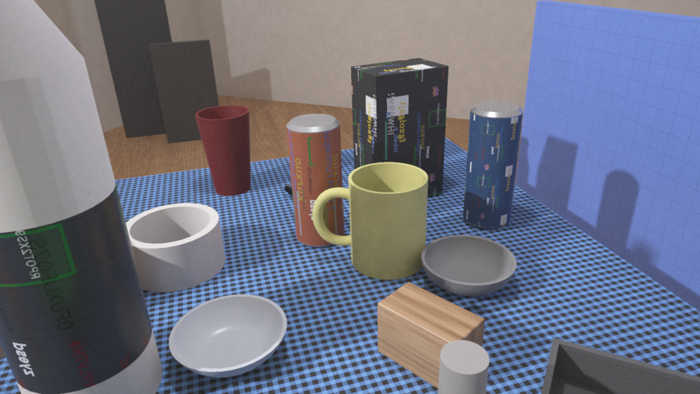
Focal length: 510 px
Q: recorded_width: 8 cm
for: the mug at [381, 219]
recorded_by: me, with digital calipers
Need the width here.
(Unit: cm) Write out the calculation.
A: Physical size ≈ 8.0 cm (as stated)
There's nothing to calculate: the width is 8.0 cm.
